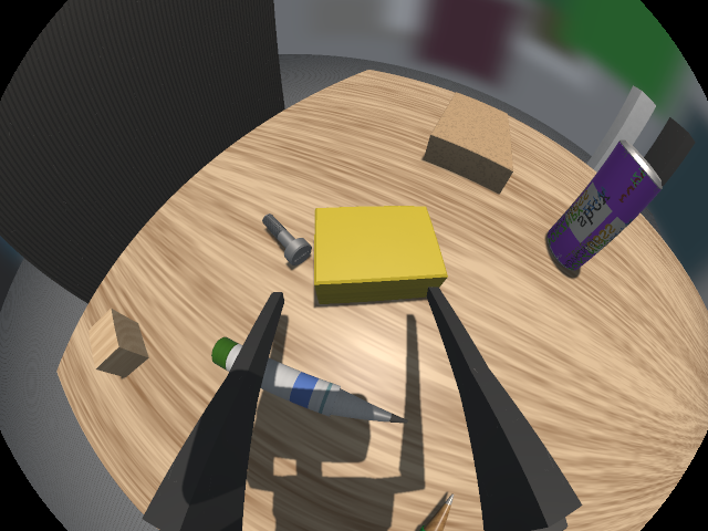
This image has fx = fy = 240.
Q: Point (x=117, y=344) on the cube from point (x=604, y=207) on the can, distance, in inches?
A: 14.4
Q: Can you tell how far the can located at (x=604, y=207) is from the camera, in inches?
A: 4.5
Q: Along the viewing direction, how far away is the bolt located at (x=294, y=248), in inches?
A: 6.1
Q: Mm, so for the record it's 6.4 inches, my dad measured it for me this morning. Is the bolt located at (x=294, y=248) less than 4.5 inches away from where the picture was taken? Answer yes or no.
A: no
